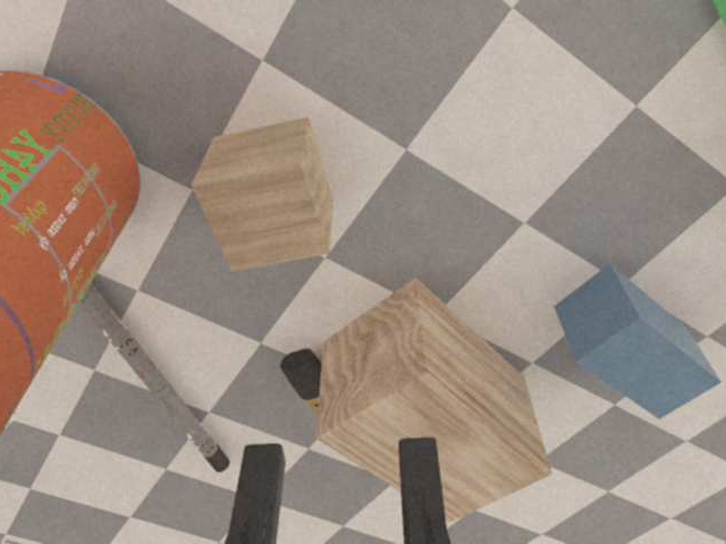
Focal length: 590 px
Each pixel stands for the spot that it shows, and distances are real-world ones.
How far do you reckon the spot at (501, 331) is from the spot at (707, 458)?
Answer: Looks like 13.3 cm.
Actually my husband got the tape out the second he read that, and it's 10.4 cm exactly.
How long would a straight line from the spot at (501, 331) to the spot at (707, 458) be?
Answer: Straight line: 10.4 cm.
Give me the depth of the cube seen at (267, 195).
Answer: The depth is 11.5 cm.
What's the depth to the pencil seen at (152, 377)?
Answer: 17.1 cm.
